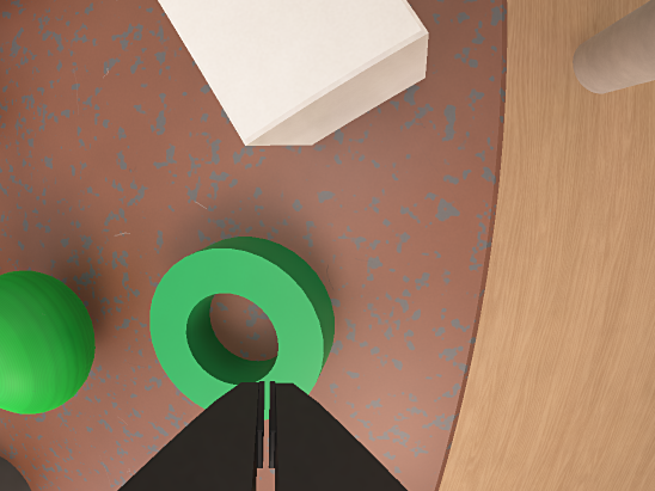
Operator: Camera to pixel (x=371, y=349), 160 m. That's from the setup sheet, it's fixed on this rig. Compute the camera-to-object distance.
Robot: That 160 m doesn't fit this picture. I'd estimate 158 mm.
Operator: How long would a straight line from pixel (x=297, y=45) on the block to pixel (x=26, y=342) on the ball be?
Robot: About 127 mm
